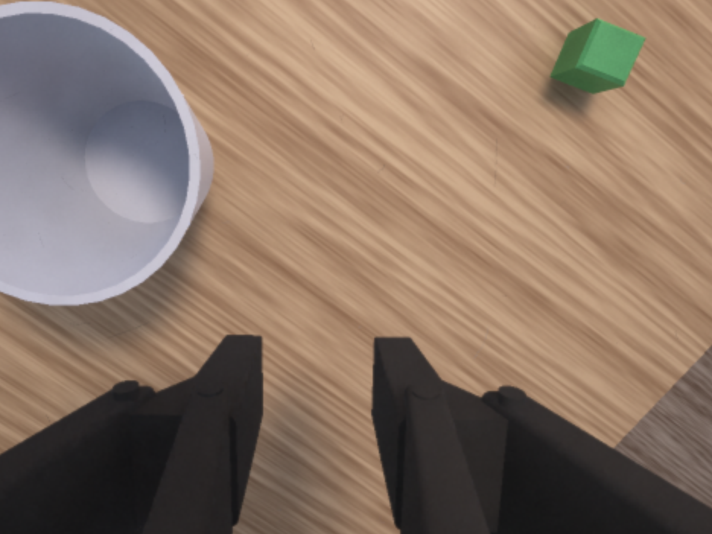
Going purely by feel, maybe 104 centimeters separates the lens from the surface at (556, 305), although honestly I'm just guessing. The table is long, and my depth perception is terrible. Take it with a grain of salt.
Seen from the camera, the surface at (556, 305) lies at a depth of 22.4 centimeters.
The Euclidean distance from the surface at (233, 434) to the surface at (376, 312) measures 14.4 centimeters.
